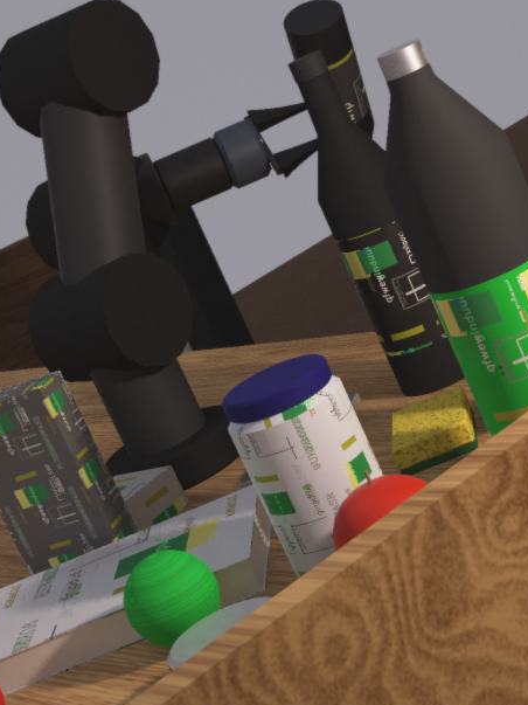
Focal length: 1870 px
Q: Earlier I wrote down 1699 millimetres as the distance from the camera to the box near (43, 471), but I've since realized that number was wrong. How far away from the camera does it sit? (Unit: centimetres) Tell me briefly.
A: It's about 149.7 cm away.
